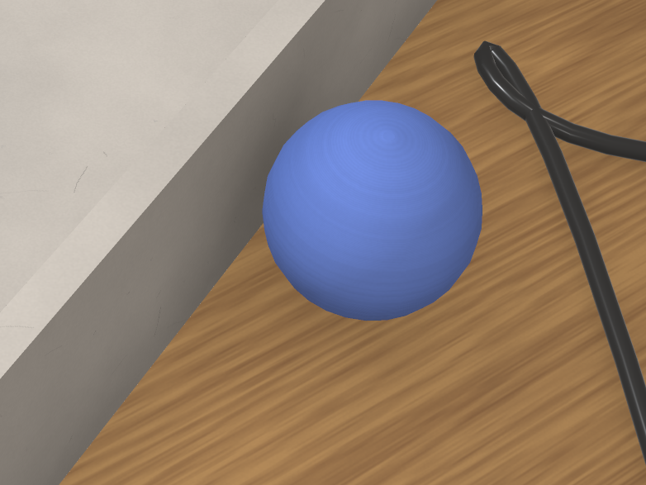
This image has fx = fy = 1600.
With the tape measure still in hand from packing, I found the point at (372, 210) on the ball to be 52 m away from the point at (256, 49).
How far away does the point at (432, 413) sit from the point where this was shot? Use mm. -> About 444 mm.
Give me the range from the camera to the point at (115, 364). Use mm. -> Estimated at 413 mm.
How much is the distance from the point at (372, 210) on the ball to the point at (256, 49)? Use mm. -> It looks closer to 52 mm, so I'd double-check that 52 m.
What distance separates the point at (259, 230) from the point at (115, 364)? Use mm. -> Around 81 mm, point to point.
